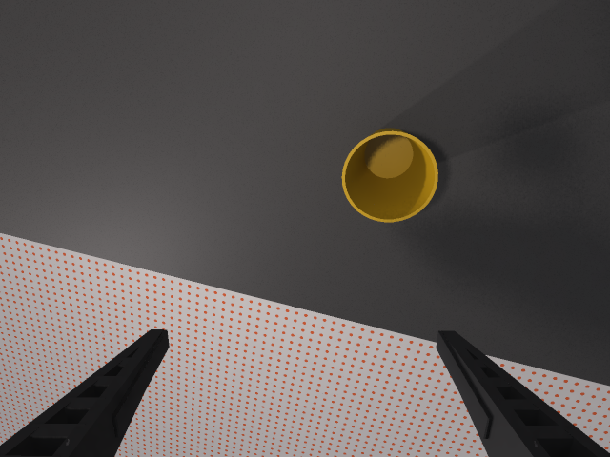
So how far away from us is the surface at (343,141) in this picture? 455 mm
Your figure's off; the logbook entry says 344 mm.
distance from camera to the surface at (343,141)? 344 mm
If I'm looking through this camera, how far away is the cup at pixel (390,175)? 345 mm
